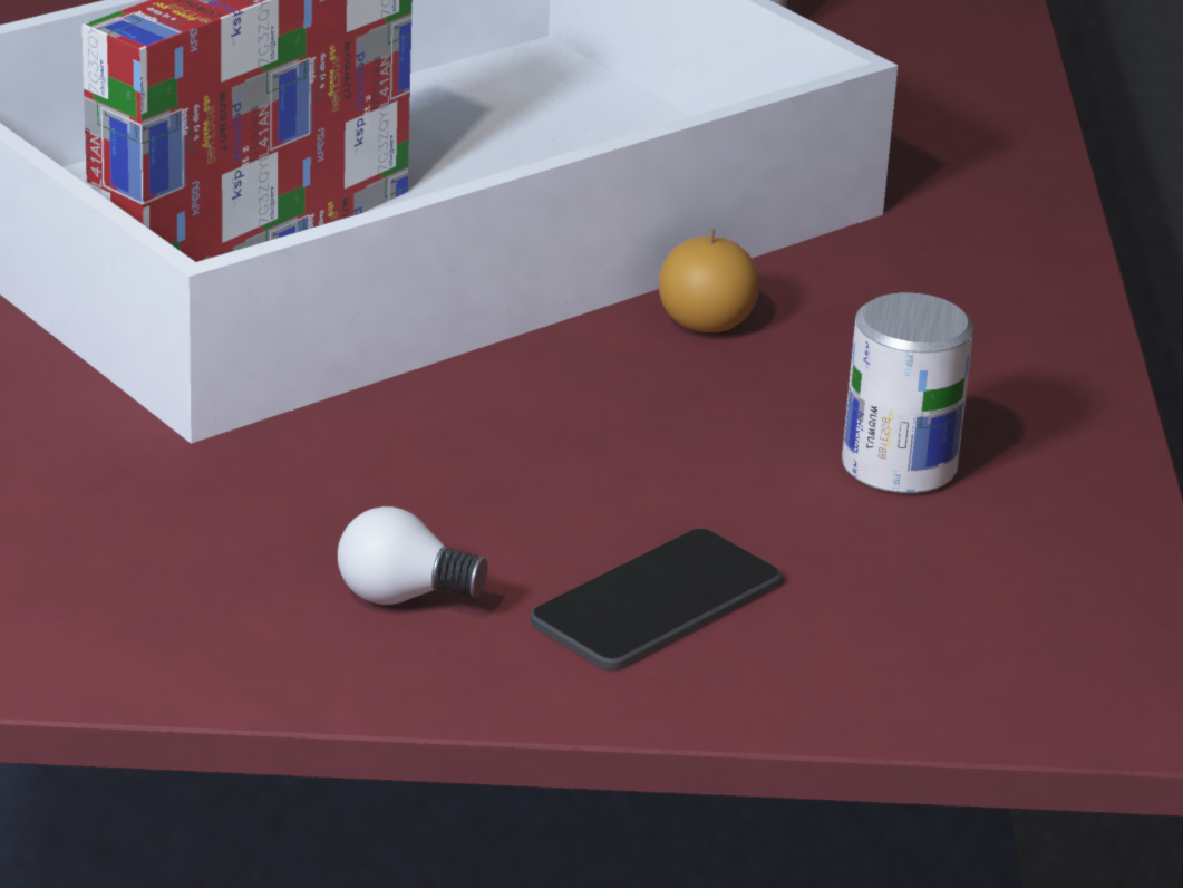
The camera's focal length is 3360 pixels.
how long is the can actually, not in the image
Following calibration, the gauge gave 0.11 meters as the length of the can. 0.11 meters
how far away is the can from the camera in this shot About 1.82 meters
